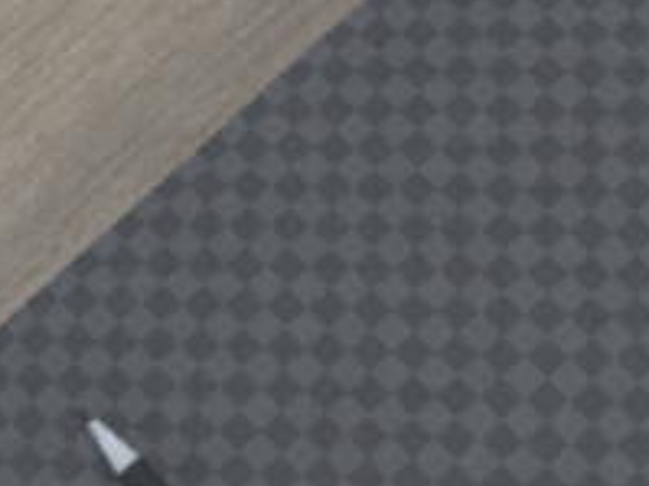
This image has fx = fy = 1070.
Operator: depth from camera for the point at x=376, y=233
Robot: approximately 40.8 centimetres
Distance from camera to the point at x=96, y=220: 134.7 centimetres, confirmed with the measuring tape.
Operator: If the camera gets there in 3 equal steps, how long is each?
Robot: 44.9 centimetres
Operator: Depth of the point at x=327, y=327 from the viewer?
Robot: approximately 43.1 centimetres
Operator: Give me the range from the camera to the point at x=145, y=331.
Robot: approximately 42.8 centimetres
